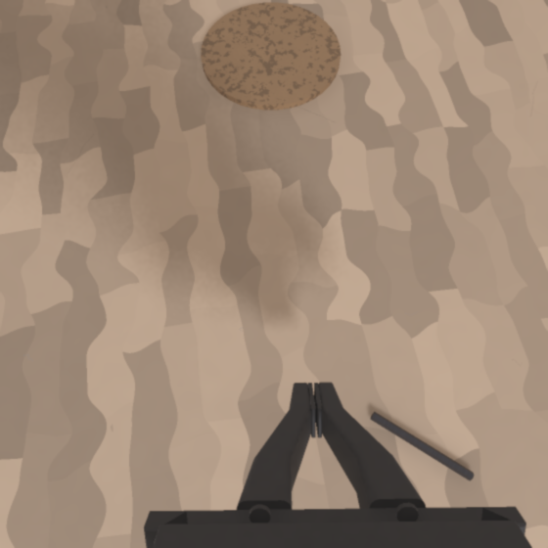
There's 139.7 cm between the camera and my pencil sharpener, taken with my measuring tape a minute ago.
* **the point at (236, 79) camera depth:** 27.4 cm.
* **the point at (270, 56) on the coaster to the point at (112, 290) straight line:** 17.5 cm.
